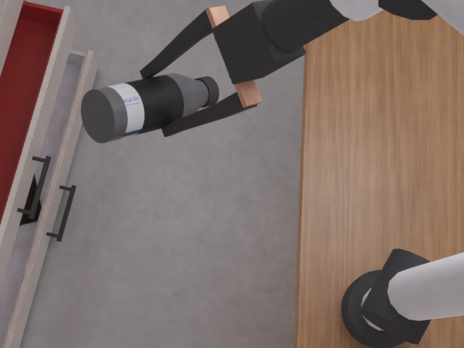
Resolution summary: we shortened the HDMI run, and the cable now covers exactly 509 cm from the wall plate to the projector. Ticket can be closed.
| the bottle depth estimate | 87 cm |
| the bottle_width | 5 cm |
